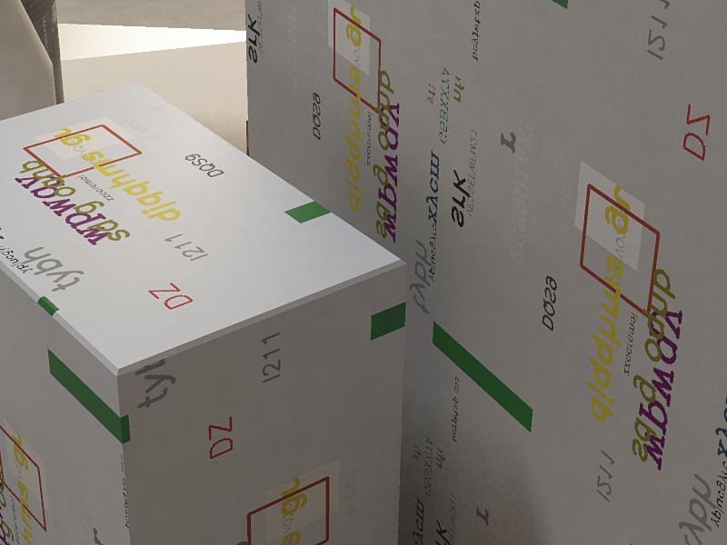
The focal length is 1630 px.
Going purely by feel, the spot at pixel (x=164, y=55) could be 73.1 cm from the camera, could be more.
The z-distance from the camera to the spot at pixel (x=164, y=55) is 76.2 cm.
